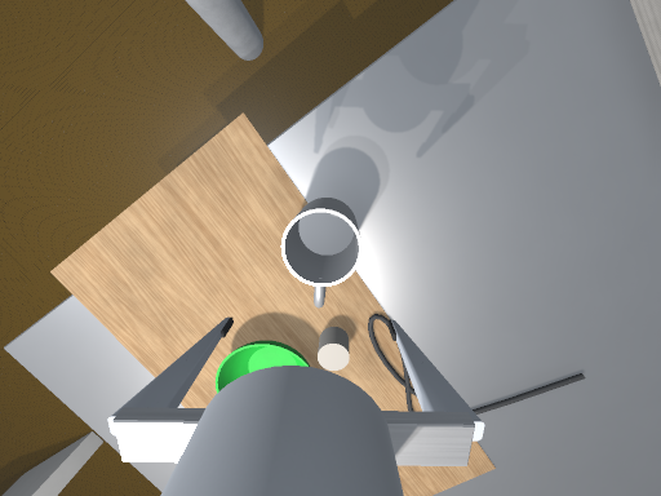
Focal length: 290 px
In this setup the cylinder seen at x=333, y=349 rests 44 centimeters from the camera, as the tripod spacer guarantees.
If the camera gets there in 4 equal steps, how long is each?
11 centimeters
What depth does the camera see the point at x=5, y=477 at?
178 centimeters
